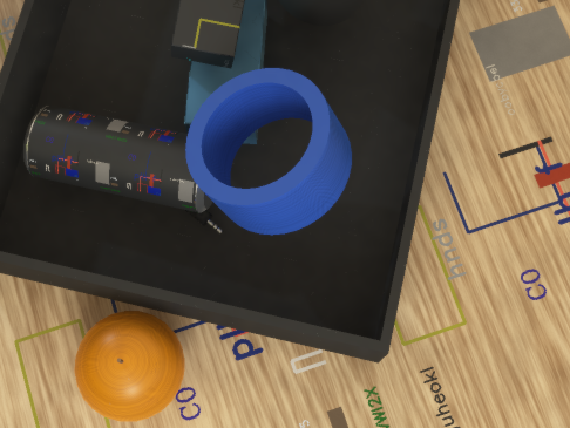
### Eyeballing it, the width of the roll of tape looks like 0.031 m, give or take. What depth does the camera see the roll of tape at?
About 0.658 m

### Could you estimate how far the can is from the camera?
About 0.666 m

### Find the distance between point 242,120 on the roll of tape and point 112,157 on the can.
About 0.094 m

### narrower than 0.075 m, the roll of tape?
No

